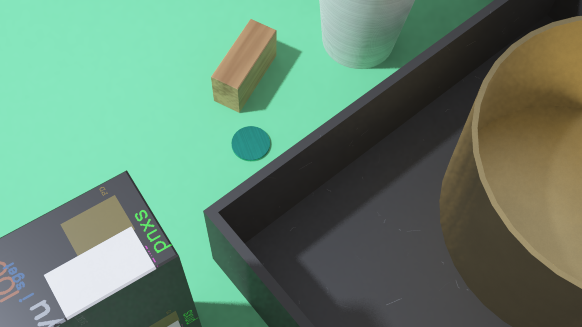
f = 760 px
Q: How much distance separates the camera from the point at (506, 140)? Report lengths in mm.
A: about 491mm
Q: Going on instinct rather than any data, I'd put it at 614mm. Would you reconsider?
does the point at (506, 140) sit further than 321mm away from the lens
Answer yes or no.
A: yes
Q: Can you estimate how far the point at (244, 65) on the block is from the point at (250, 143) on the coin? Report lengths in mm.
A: about 50mm
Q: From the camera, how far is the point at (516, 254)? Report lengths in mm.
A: about 374mm
